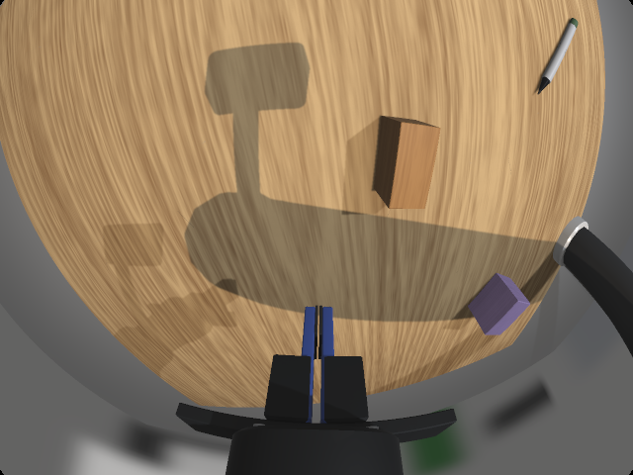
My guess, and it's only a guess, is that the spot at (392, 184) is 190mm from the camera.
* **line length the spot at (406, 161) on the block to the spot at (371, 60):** 77mm
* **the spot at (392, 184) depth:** 152mm
